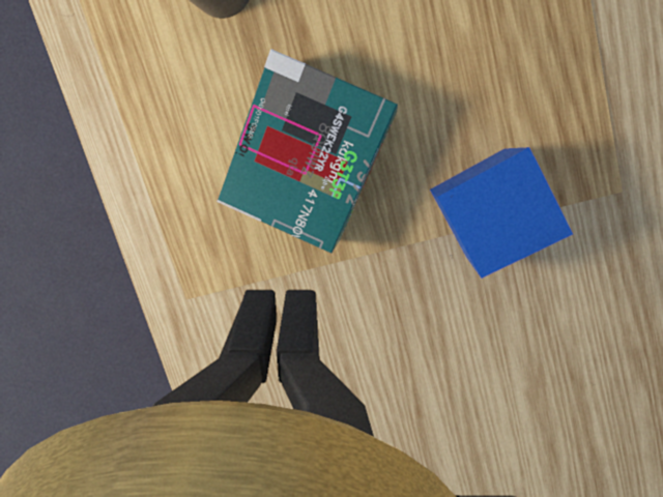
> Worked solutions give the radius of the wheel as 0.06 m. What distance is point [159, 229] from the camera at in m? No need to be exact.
Around 0.29 m
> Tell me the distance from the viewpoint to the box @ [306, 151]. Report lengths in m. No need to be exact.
Around 0.23 m
